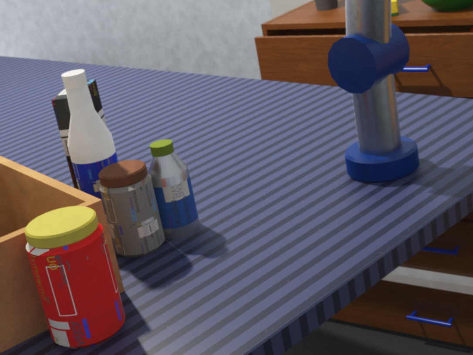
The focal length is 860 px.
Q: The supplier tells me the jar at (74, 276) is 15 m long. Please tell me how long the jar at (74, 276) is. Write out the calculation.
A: 15 m can't be right, so I'll go by the picture.
Depth ≈ 92.4 cm
Edges: (56, 209), (94, 345)
Size in pixels = √((94 − 56)² + (345 − 209)²) = 141 px
Real size = depth × size in pixels / focal length = 92.4 × 141 / 860 = 15.1 cm
